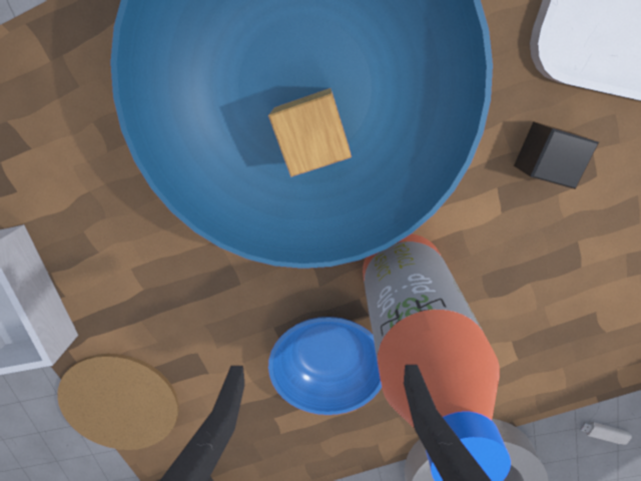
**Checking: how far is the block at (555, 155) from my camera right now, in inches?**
About 10.6 inches from the camera.

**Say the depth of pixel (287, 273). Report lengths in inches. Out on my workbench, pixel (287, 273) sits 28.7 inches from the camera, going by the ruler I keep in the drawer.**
I'll go with the given 28.7 inches.

